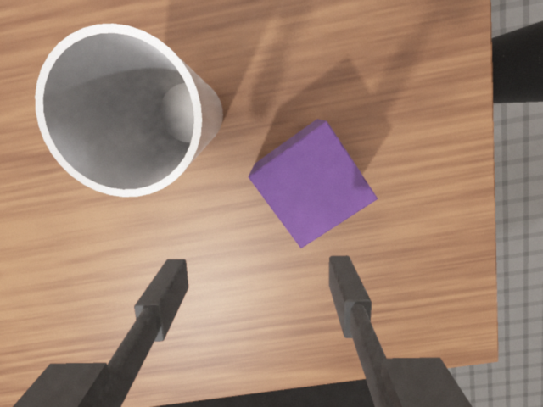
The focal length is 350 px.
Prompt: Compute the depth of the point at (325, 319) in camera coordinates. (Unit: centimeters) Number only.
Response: 29

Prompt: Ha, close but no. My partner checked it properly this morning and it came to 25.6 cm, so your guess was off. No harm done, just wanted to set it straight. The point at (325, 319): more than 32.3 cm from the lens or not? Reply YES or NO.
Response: NO.

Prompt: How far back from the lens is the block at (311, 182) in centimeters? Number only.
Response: 18.1

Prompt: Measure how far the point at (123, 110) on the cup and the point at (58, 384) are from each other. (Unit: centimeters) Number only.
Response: 13.5

